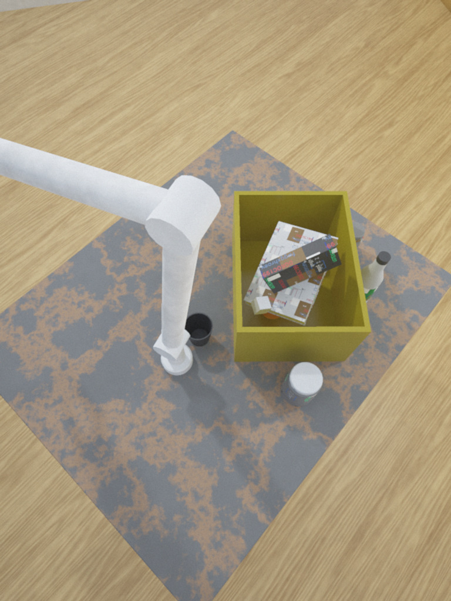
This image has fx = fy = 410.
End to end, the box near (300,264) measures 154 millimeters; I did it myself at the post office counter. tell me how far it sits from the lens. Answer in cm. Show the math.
Physical size = 15.4 cm (your figure)
Endpoints: (264, 281), (336, 248)
Size in the image = sqrt((336 - 264)^2 + (281 - 248)^2) = 79 px
Distance = focal length * physical size / size in the image = 410 * 15.4 / 79 = 79.9 cm
